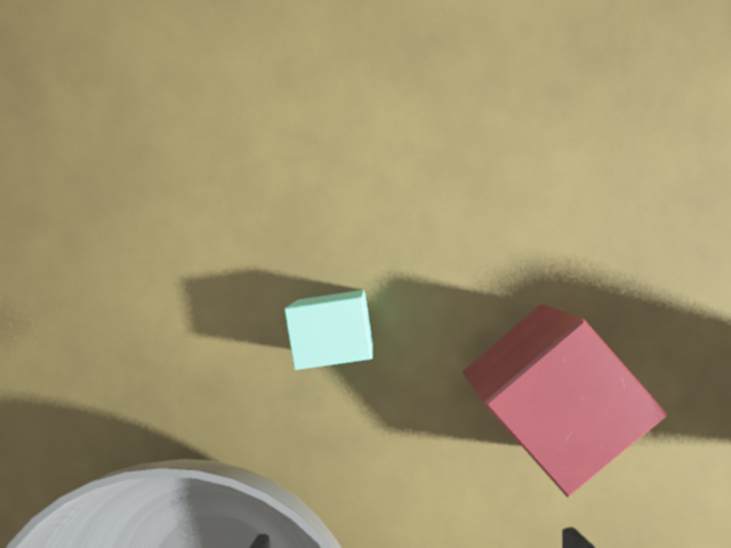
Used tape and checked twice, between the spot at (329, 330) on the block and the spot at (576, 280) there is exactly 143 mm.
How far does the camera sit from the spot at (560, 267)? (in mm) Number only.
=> 278
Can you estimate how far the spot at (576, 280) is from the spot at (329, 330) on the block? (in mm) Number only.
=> 143
